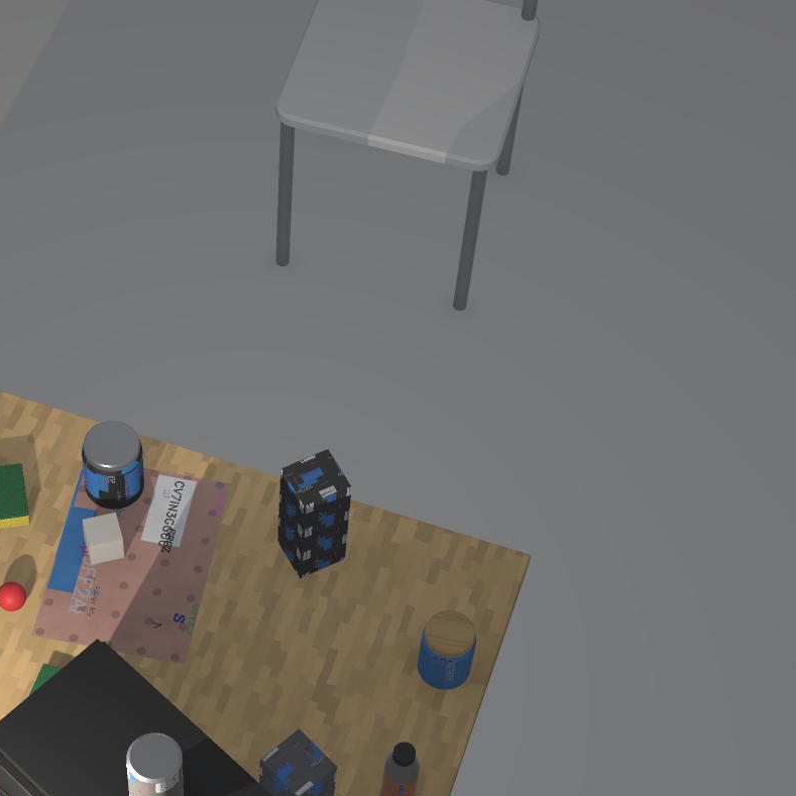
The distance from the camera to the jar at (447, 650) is 298 cm.
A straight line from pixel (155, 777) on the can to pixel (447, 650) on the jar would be 59 cm long.
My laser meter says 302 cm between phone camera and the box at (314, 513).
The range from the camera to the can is 254 cm.
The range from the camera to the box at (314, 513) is 302 cm.
